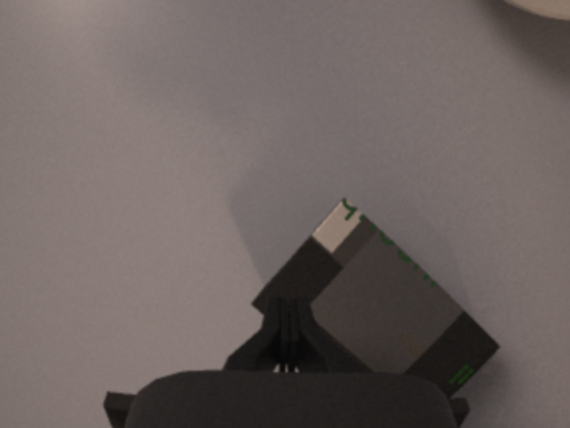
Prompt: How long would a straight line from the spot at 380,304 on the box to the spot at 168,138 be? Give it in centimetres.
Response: 14.7

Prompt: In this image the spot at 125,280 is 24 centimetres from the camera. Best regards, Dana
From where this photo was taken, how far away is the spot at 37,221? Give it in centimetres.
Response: 24.7

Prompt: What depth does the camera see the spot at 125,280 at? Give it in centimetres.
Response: 24

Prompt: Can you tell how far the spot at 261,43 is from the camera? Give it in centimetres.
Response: 22.6

